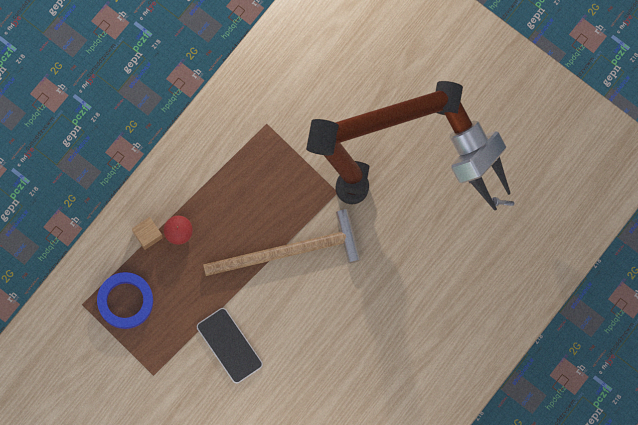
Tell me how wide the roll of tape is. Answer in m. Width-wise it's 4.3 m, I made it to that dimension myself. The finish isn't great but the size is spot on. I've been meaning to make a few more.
About 0.11 m, going by the photo. Is 4.3 m a typo?
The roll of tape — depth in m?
4.58 m
